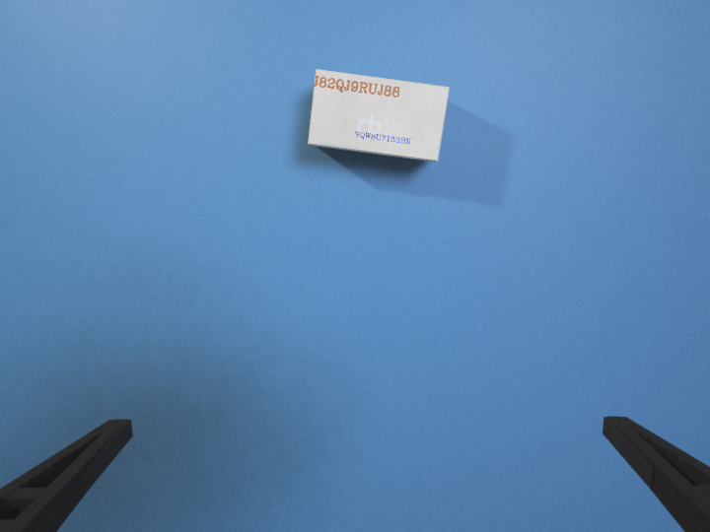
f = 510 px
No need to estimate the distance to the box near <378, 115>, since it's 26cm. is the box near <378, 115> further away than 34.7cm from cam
No
